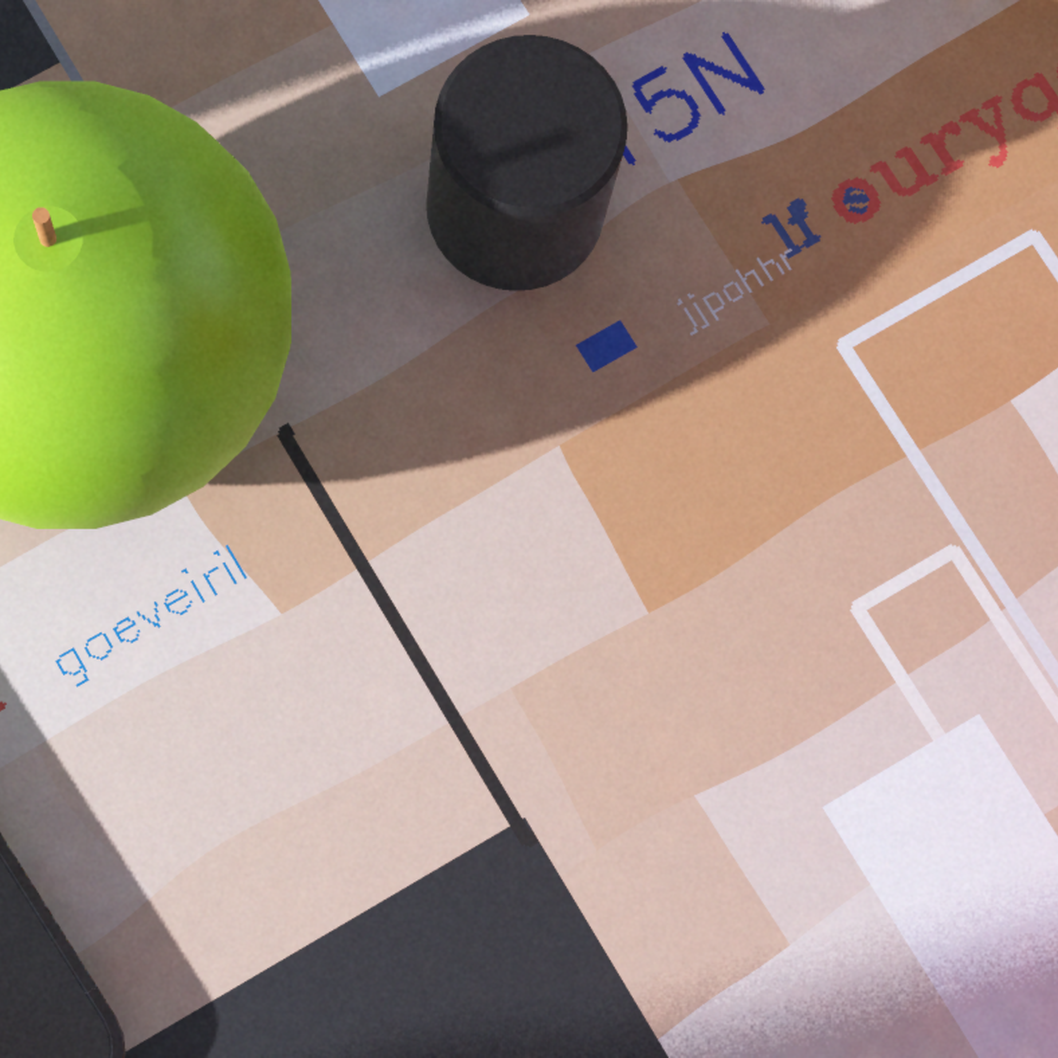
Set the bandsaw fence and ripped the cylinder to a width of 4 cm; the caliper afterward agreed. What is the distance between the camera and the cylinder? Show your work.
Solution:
Actual size = 4.0 cm (from the question)
Edges: (432, 153), (616, 172)
Size in pixels = sqrt((616 - 432)**2 + (172 - 153)**2) = 185 px
Focal length ~ 2700 px
Distance = focal length * actual size / size in pixels = 2700 * 4.0 / 185 = 58.4 cm
